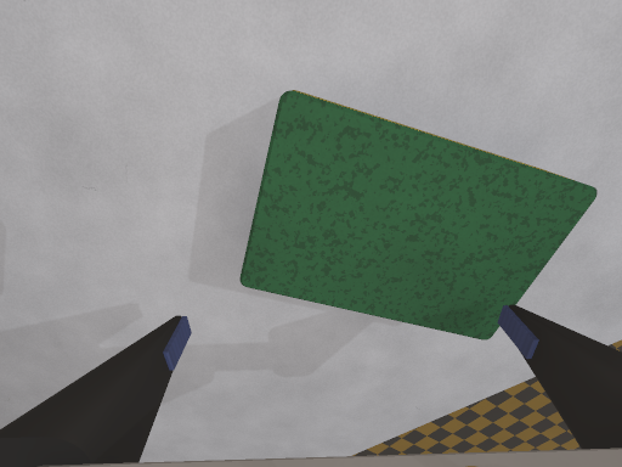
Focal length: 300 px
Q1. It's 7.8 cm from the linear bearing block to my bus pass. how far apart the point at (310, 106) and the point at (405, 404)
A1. 17.2 cm

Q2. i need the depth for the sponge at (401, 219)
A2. 9.2 cm

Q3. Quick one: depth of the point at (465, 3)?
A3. 8.9 cm

